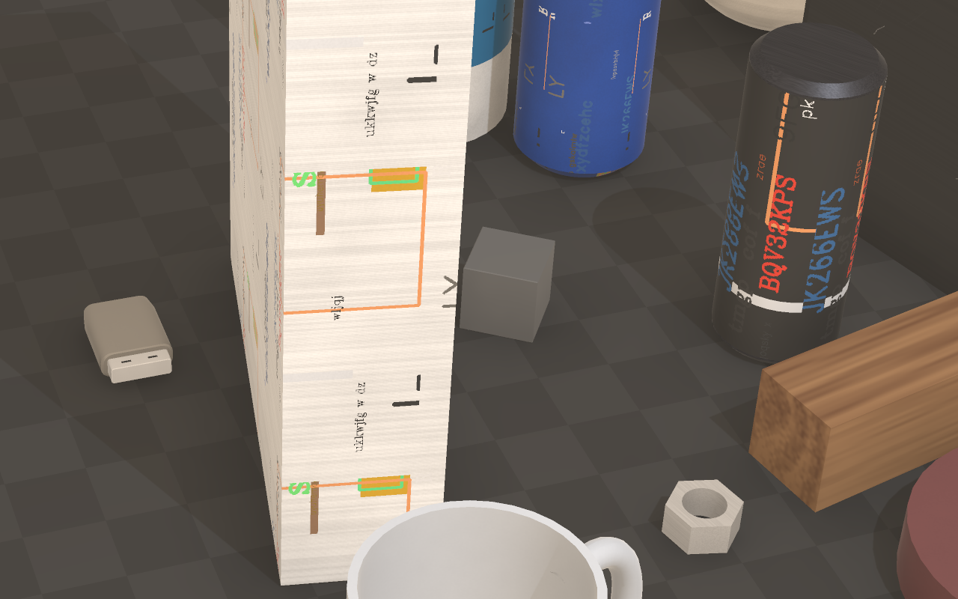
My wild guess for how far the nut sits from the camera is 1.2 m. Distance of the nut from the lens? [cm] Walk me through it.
Real span ≈ 2.8 cm
Edge pixels: (665, 511), (740, 522)
Span in pixels = √((740 − 665)² + (522 − 511)²) = 76 px
Focal length ≈ 2400 px
Depth = focal length × real span ÷ span in pixels = 2400 × 2.8 ÷ 76 = 88.4 cm
